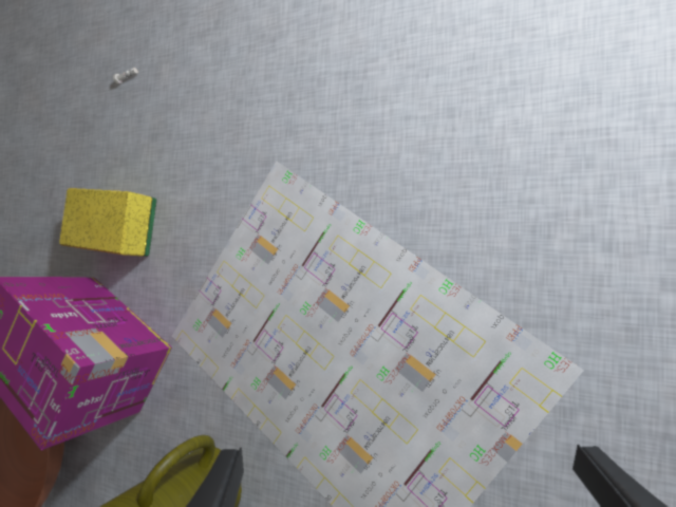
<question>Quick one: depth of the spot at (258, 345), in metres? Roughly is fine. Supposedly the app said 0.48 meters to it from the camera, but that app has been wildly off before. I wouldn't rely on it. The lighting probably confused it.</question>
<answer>0.34</answer>
